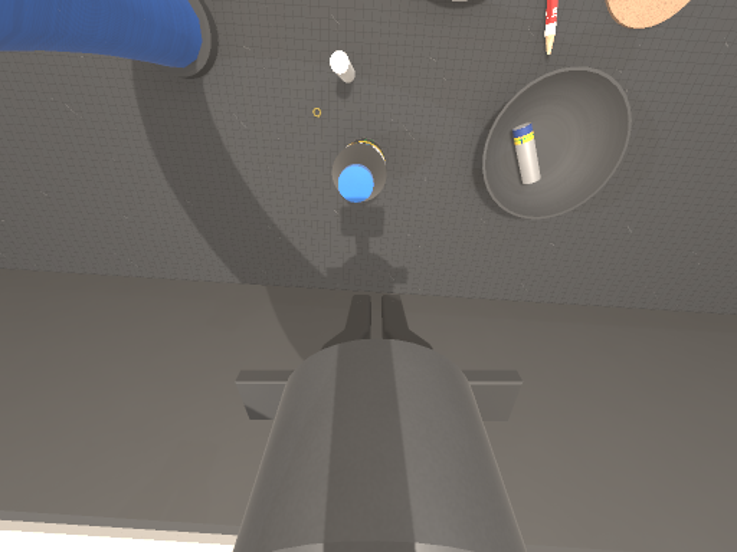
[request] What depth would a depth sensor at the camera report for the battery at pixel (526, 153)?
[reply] approximately 35.5 centimetres
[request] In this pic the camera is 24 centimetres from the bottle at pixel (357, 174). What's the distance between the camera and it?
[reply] 24 centimetres
